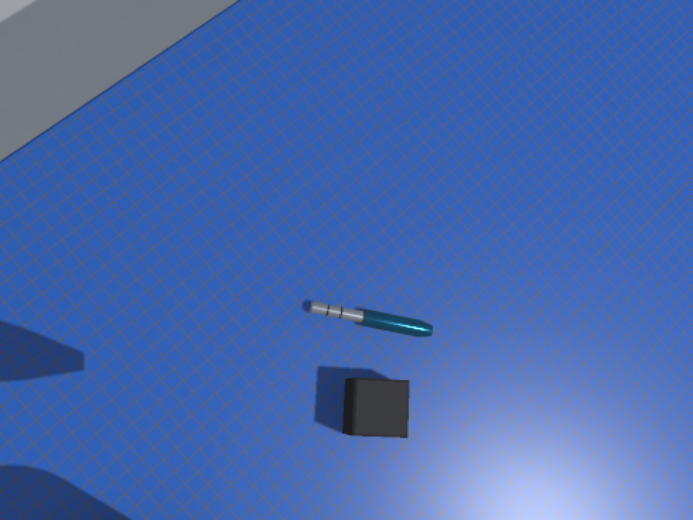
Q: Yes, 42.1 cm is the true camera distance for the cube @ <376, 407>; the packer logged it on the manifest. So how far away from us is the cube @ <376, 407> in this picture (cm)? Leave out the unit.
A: 42.1
